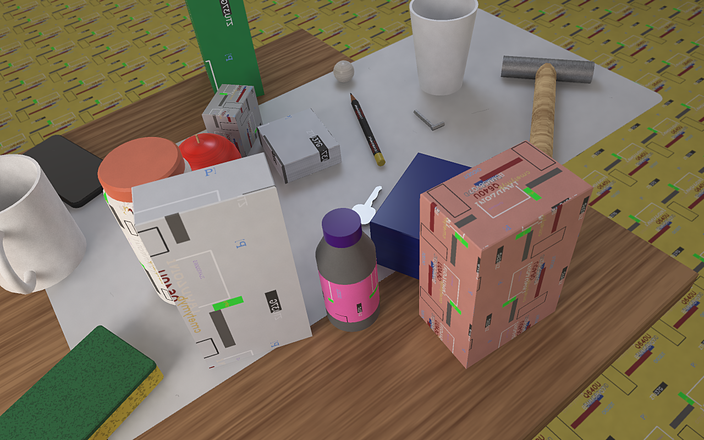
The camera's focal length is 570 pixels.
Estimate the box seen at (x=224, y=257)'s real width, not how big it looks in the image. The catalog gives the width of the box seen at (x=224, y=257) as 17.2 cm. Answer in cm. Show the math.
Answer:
Physical span: about 17.2 cm (your figure)
There's nothing to calculate: the width is 17.2 cm.
